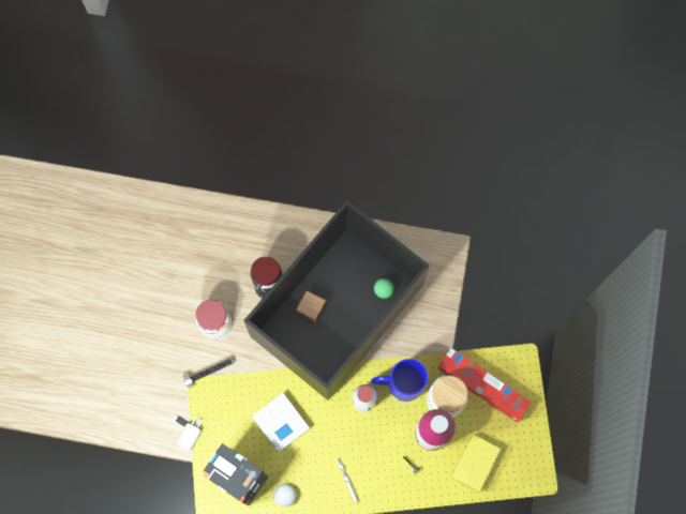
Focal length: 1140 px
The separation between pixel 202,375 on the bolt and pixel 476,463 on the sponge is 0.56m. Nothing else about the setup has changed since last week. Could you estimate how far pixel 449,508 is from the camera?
About 2.97m.
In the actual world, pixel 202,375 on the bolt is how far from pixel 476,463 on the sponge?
0.56m.
